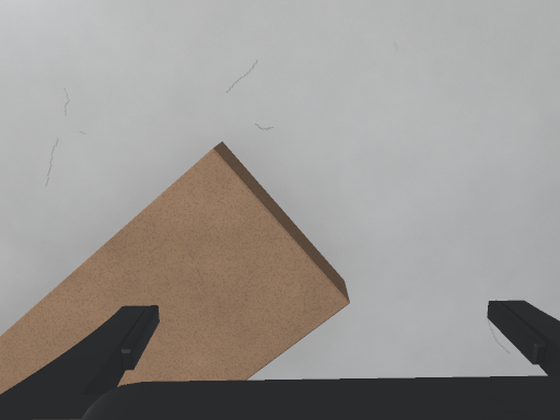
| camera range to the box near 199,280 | 22.2 centimetres. |
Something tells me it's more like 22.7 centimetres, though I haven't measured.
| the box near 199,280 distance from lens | 22.2 centimetres. |
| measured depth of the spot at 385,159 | 23.3 centimetres. |
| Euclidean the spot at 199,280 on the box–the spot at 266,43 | 11.7 centimetres. |
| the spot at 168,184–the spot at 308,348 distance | 11.9 centimetres. |
